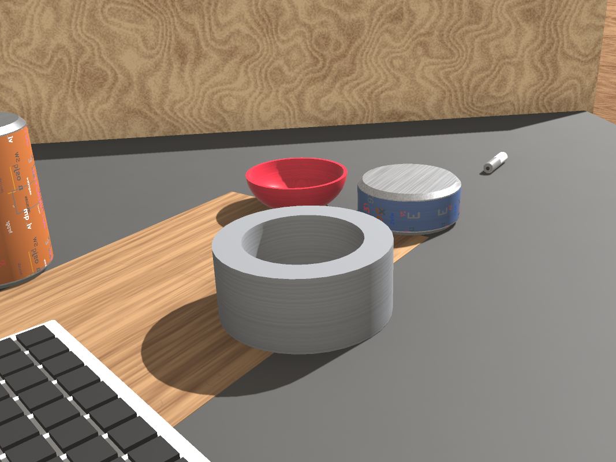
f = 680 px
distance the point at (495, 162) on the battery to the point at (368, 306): 33.9 cm
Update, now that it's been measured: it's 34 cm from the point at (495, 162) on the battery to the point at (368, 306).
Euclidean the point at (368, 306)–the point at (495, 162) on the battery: 34 cm
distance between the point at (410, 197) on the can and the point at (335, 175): 11.1 cm
